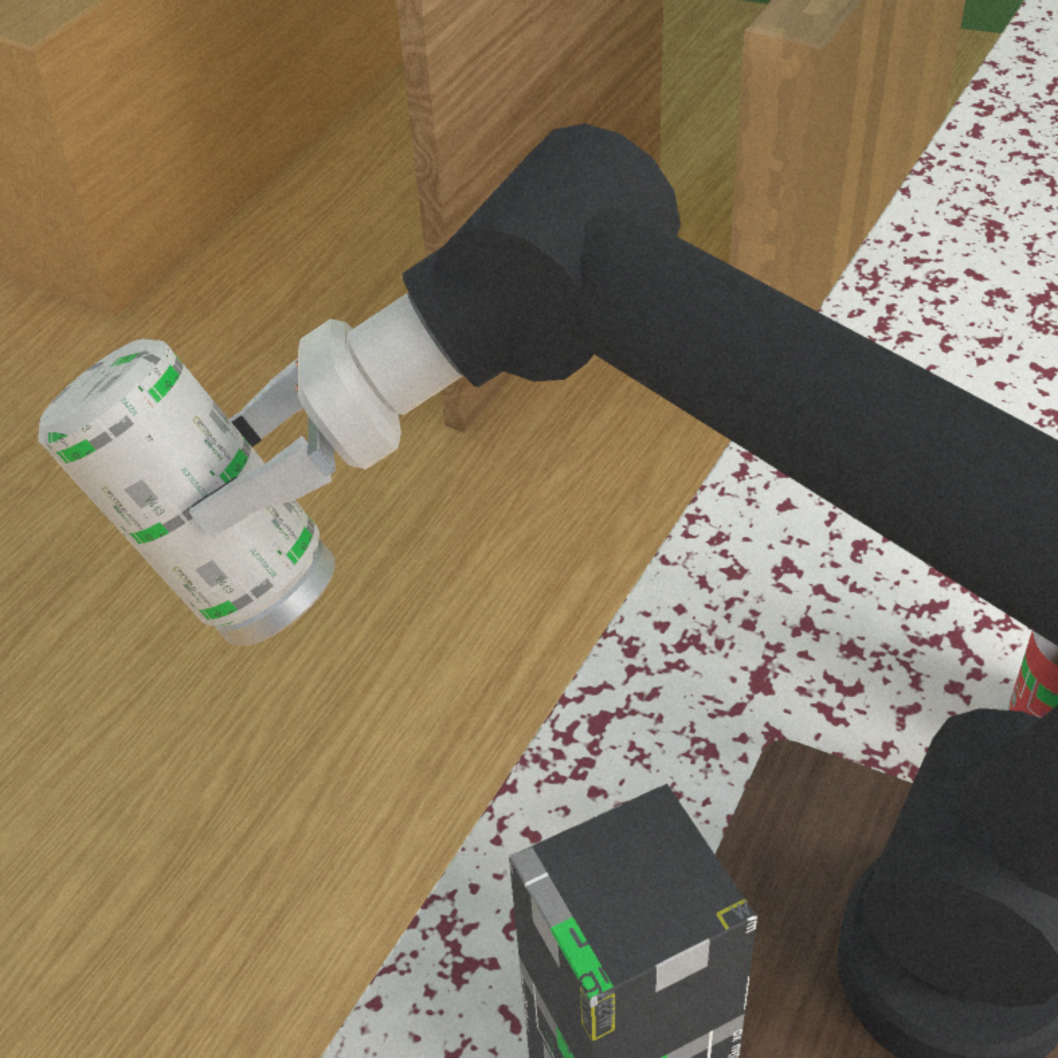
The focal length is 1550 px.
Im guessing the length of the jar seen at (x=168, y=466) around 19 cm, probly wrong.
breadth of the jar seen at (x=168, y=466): 7 cm
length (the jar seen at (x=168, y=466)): 16 cm
